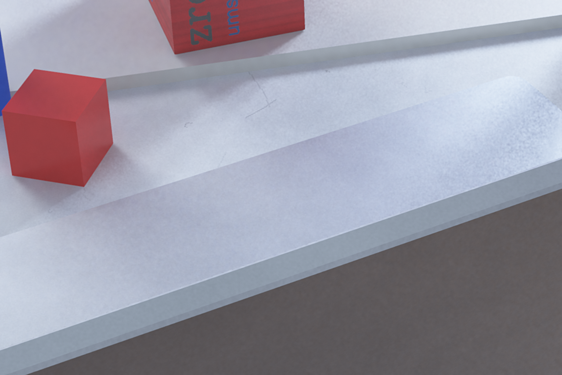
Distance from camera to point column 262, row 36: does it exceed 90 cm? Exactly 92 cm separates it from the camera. Yes.
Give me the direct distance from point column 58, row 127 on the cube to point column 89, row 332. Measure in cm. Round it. Measured in 3D, the distance from point column 58, row 127 on the cube to point column 89, row 332 is 43 cm.
